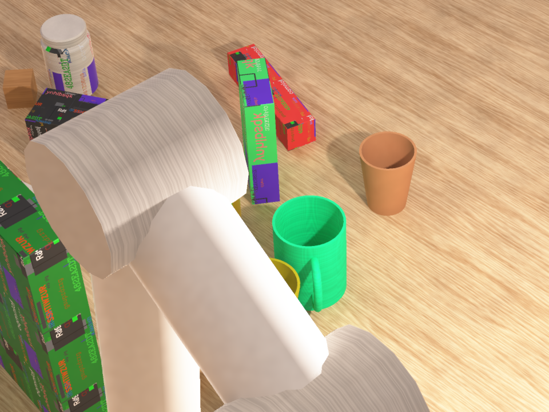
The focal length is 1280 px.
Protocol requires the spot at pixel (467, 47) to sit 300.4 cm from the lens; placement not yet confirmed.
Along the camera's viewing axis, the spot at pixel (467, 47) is 183.5 cm out.
